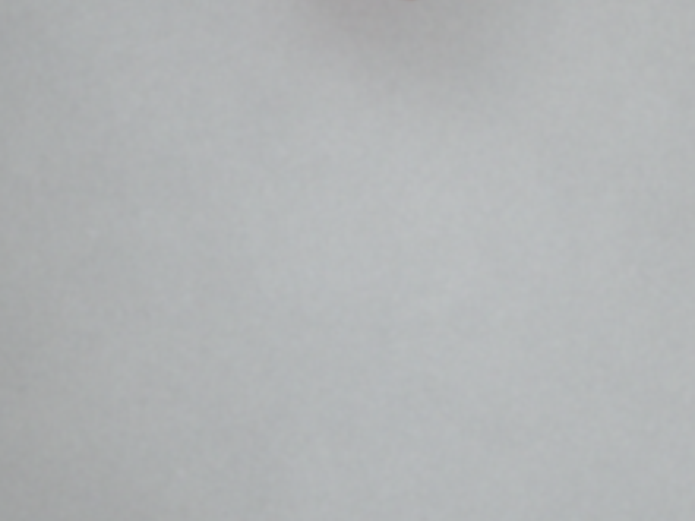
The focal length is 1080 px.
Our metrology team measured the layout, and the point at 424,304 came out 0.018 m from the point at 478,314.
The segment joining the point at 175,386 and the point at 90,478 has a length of 0.048 m.
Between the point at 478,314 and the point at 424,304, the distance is 0.018 m.
